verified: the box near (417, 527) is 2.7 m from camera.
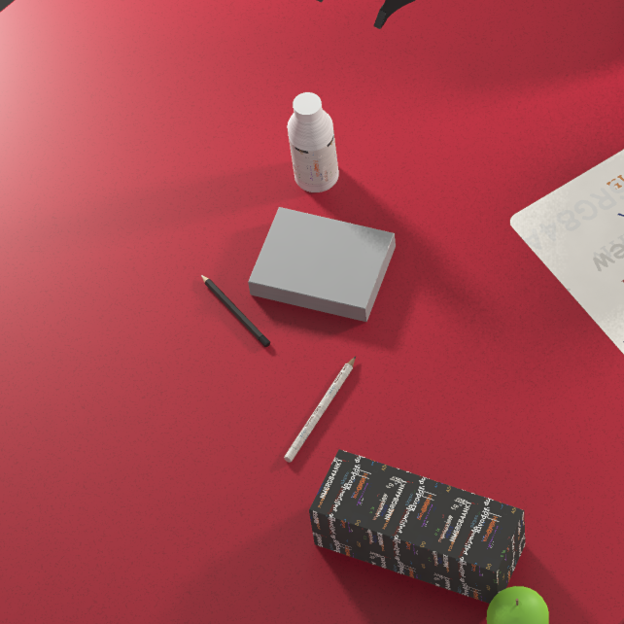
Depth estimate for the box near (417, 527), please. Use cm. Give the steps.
Distance ≈ 270.0 cm (from the question)
So the depth is 270.0 cm.
